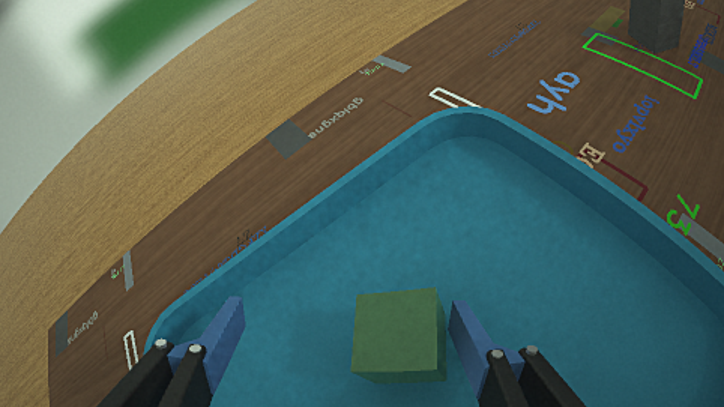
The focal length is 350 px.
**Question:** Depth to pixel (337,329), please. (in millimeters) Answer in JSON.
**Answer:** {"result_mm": 192}

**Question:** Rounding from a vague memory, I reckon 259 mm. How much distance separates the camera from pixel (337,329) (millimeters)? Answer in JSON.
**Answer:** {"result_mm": 192}

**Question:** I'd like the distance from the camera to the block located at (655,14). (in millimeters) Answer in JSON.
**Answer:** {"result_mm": 204}

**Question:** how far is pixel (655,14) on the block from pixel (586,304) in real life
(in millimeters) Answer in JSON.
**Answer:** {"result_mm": 269}

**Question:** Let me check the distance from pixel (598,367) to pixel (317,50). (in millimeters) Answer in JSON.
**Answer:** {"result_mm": 2314}

